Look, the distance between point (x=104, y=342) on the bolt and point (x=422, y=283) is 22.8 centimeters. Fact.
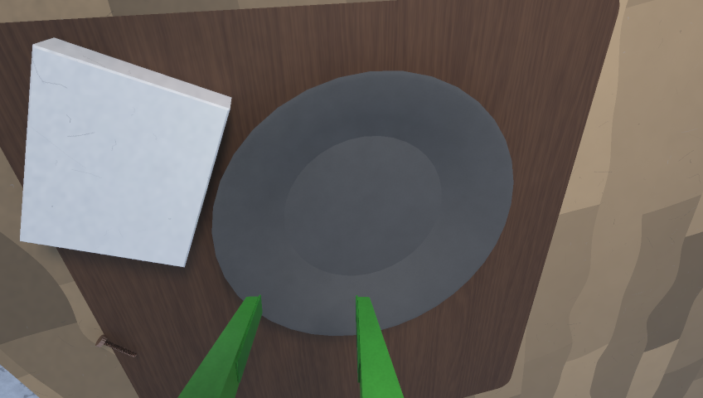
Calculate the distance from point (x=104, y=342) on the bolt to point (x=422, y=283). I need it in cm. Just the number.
22.8
